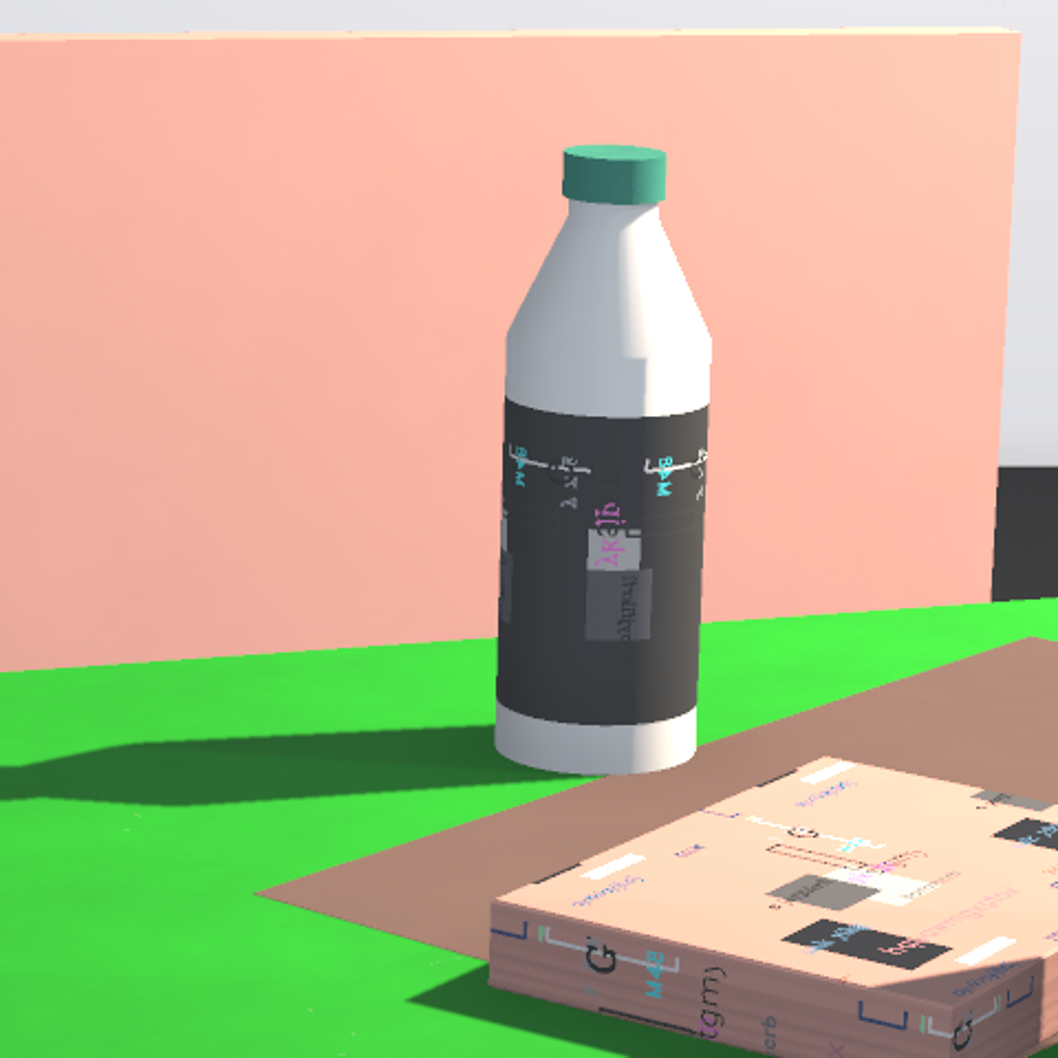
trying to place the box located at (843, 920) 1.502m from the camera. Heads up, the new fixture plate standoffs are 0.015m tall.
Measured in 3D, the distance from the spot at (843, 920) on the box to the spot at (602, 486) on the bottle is 0.218m.
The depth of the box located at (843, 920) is 1.074m.
